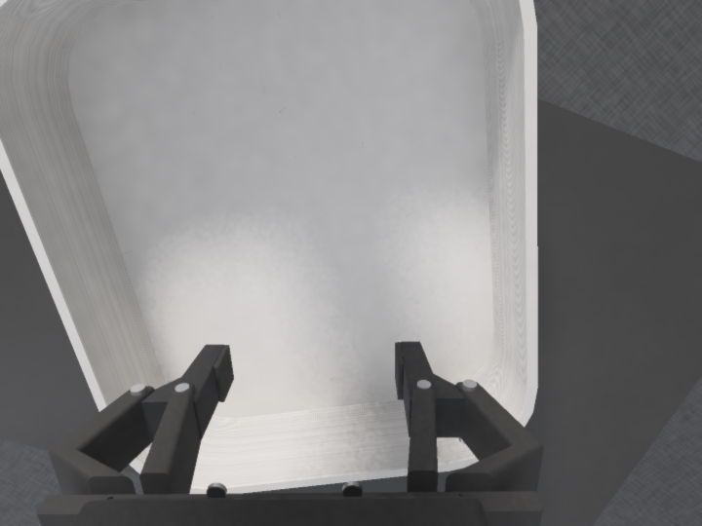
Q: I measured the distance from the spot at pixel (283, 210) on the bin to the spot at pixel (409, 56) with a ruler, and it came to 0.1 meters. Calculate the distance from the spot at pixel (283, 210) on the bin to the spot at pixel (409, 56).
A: 0.1 meters
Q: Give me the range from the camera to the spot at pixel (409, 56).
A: 0.221 meters
